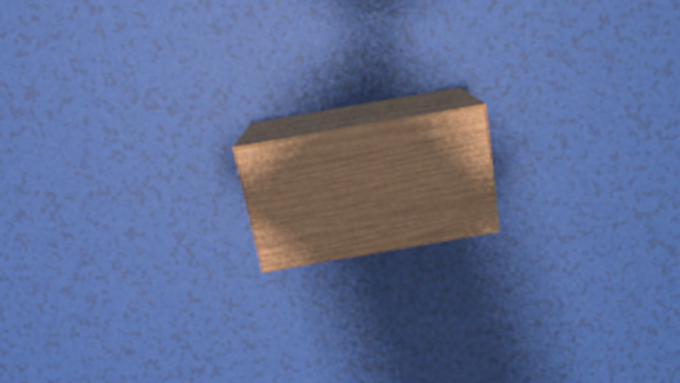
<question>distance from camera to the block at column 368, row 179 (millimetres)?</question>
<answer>249 mm.</answer>
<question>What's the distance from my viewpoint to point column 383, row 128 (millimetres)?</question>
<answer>244 mm.</answer>
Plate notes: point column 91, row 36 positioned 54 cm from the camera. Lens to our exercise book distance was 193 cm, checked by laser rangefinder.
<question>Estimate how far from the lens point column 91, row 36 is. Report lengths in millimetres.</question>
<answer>540 mm.</answer>
